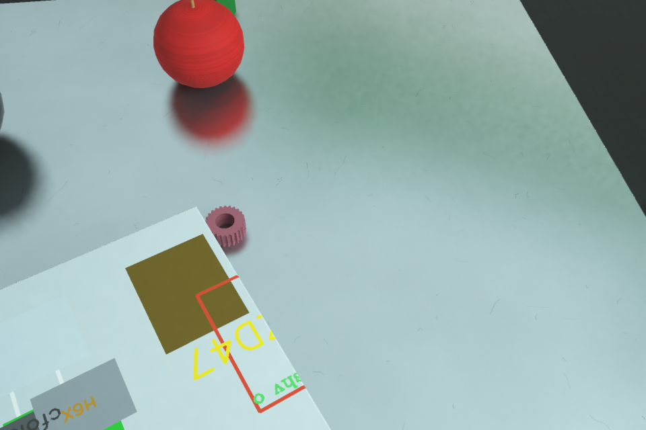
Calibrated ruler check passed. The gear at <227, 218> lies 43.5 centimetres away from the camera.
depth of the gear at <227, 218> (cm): 43.5
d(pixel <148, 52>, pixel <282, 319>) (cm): 30.4
